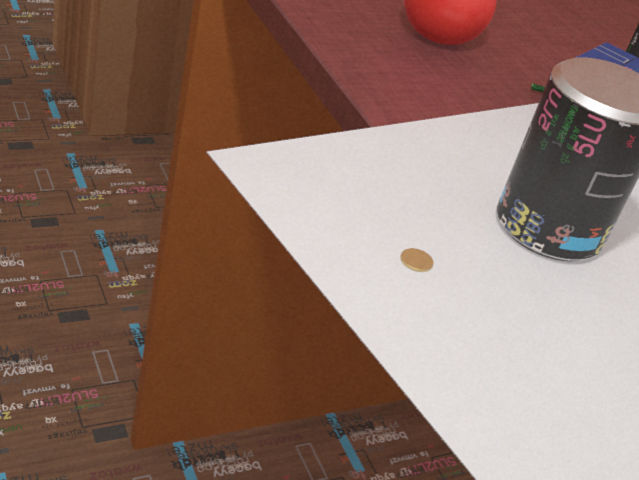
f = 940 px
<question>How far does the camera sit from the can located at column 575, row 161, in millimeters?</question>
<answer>That's 553 millimeters.</answer>
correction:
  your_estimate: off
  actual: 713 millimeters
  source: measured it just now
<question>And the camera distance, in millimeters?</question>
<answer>The depth is 713 millimeters.</answer>
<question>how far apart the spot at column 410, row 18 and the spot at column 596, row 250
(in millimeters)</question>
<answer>Straight line: 393 millimeters.</answer>
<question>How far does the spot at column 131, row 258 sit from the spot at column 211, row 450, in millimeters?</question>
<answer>585 millimeters</answer>
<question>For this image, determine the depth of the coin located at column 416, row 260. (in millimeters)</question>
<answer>724 millimeters.</answer>
